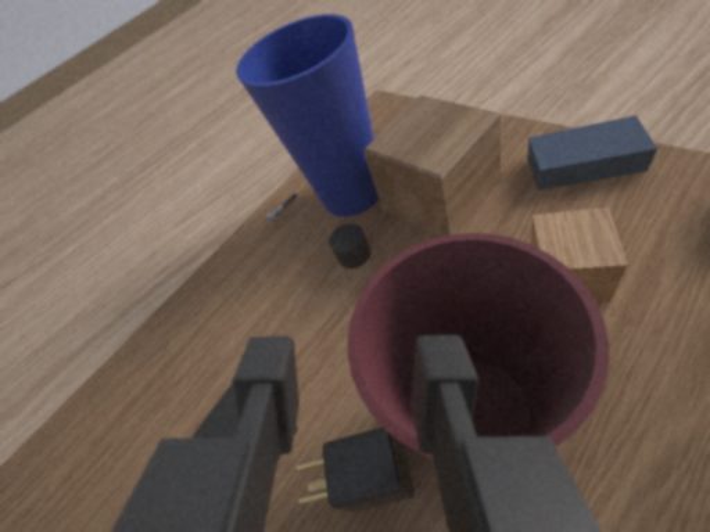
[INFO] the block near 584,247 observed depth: 182 mm
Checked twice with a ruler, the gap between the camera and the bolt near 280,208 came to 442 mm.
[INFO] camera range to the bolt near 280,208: 442 mm
